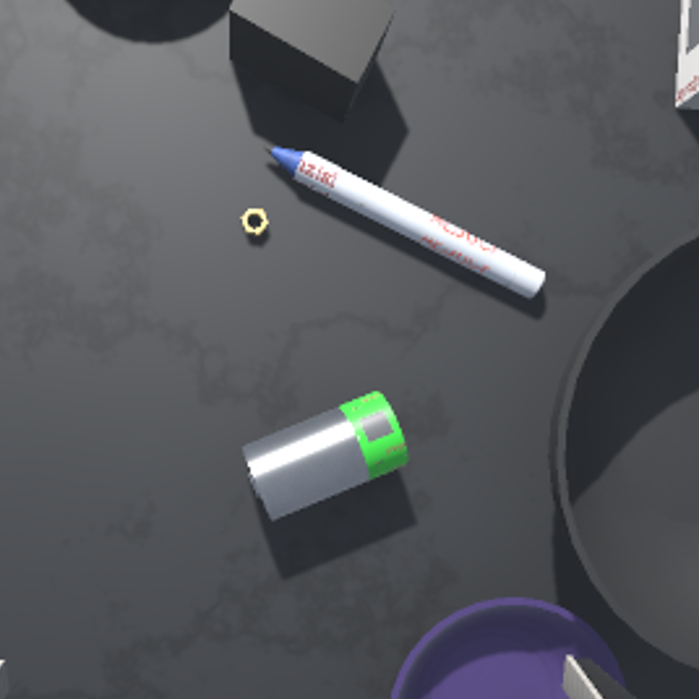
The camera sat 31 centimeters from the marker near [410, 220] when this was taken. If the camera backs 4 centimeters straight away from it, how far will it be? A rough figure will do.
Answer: It works out to 35 centimeters.
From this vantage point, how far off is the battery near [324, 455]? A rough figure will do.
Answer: 27 centimeters.
